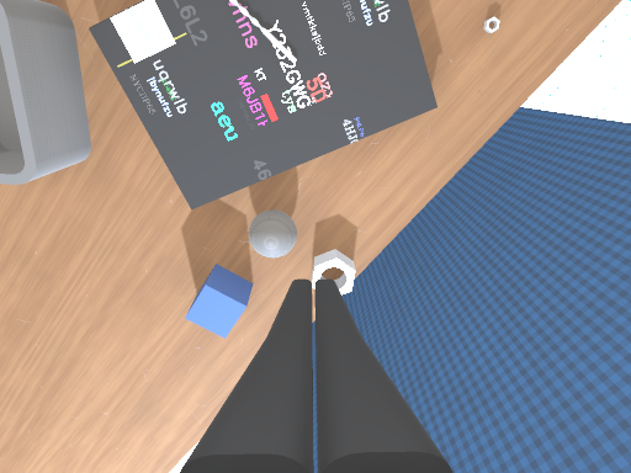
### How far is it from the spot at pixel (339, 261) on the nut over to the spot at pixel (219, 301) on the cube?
0.113 m.

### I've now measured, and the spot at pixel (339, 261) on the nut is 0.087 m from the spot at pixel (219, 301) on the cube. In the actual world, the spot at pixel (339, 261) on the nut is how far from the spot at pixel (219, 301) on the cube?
0.087 m.

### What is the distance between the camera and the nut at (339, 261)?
0.273 m.

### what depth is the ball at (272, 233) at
0.247 m.

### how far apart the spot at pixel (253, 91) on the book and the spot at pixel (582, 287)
0.415 m.

